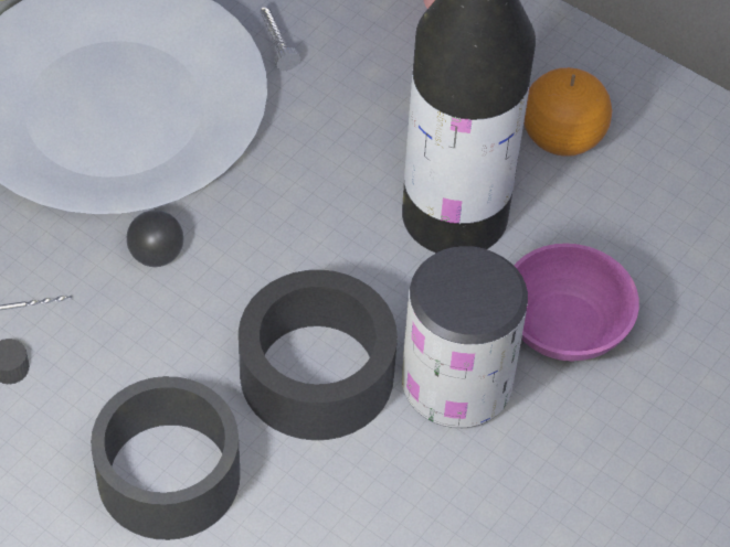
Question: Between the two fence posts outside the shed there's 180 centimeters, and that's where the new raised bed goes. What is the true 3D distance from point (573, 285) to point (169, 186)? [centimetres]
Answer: 29.2

